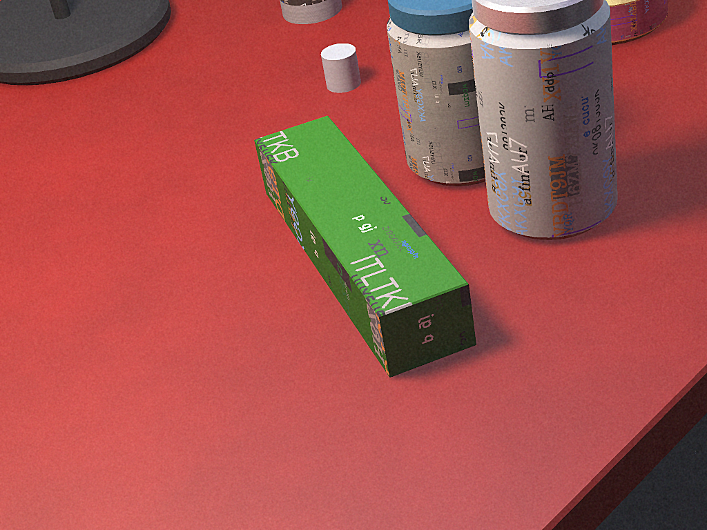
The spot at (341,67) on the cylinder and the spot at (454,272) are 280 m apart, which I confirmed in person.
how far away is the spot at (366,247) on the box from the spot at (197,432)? ~126 mm.
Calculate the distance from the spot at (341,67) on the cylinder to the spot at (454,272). 280 m can't be right. It looks like about 279 mm.
